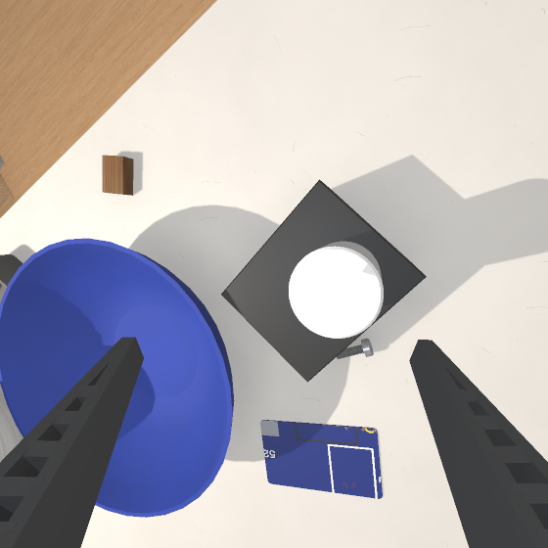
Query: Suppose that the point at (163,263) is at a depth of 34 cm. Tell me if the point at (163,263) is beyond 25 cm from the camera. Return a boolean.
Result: True
